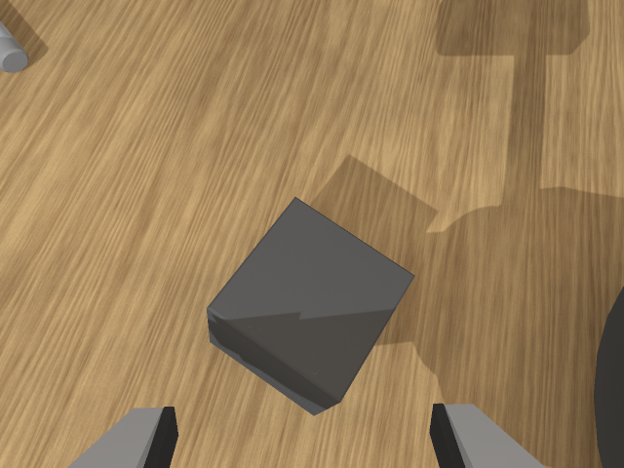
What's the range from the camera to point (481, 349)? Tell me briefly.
About 20.5 cm.
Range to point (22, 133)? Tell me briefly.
Close to 21.1 cm.
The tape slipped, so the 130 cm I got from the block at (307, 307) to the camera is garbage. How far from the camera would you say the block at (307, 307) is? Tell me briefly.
15.1 cm from the camera.
